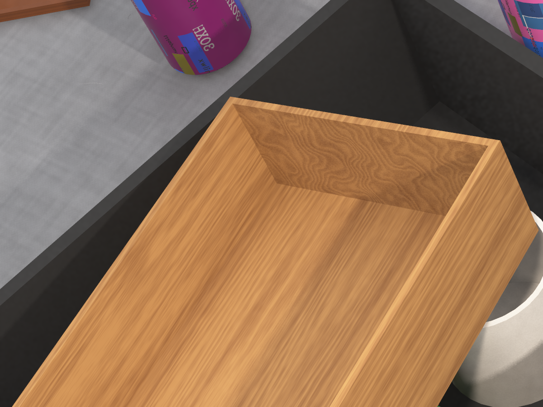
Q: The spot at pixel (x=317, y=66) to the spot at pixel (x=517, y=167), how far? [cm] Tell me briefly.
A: Close to 13.2 cm.
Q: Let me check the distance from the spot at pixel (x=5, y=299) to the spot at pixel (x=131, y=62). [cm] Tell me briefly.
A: About 29.3 cm.
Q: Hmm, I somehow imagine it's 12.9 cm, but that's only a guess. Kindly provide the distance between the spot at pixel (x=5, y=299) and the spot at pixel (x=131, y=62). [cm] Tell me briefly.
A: Somewhere around 29.3 cm.
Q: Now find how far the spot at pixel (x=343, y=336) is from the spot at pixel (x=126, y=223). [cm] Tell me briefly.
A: Straight line: 14.9 cm.
